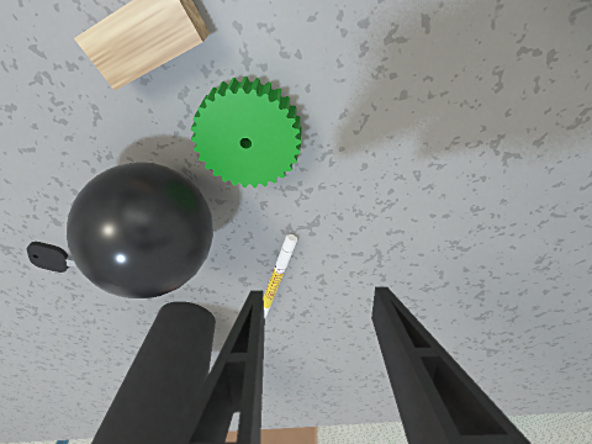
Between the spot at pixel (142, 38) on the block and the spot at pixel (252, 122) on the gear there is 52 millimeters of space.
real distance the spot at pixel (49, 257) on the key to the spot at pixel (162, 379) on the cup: 114 millimeters.
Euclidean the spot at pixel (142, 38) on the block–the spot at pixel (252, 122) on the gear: 52 millimeters.
